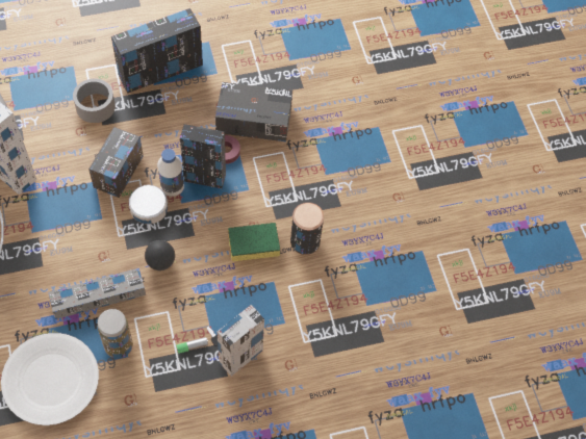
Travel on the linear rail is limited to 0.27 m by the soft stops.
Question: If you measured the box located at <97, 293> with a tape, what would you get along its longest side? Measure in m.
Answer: About 0.2 m

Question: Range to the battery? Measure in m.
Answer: About 2.03 m

